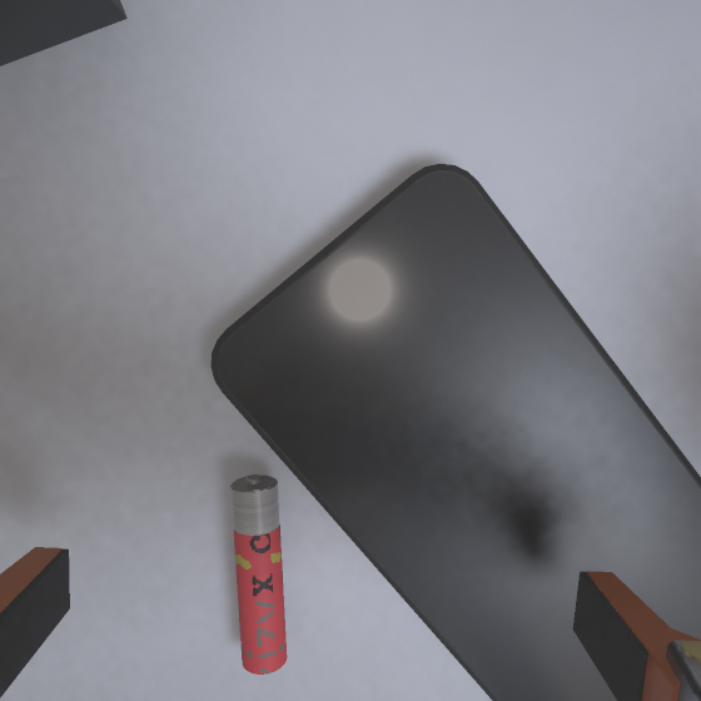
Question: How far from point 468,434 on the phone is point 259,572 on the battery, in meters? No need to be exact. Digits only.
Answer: 0.06

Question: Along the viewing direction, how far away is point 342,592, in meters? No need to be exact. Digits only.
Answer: 0.14

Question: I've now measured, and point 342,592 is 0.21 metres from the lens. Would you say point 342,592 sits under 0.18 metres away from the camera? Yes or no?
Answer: no

